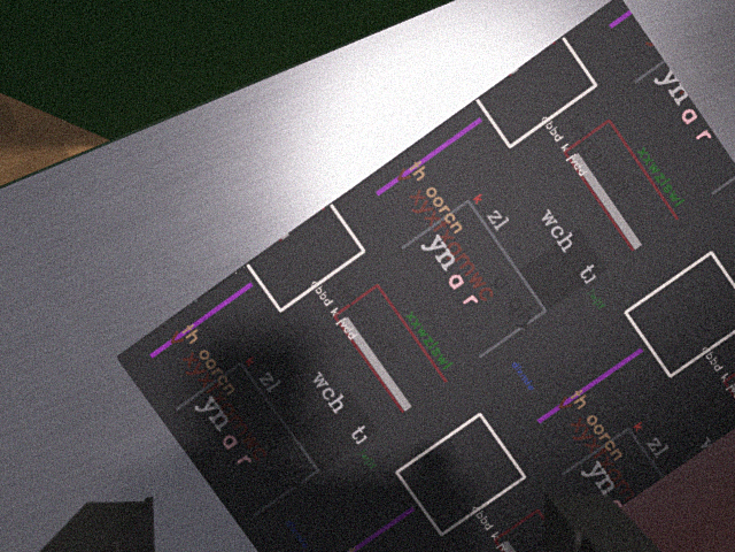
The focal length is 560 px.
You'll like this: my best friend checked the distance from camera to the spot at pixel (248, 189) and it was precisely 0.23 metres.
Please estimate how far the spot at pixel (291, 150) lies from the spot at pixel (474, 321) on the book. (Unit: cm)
10.1 cm.

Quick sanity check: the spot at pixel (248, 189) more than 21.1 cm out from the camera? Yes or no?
Yes.

